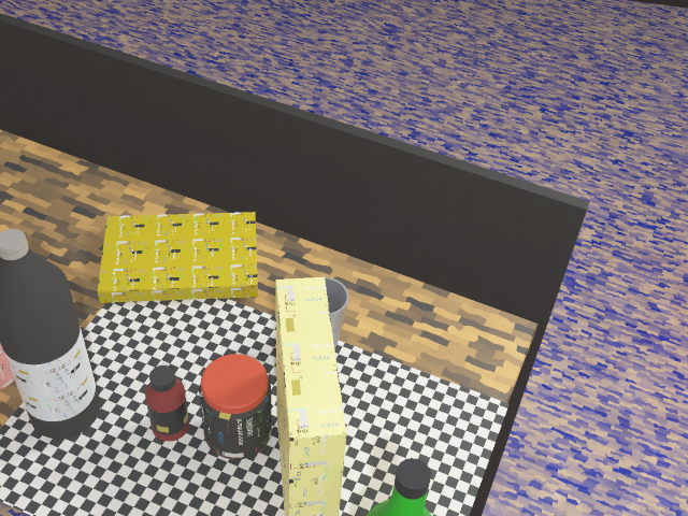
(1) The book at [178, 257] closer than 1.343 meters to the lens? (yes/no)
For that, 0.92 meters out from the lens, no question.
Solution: Yes
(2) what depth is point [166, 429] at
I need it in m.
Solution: 0.771 meters
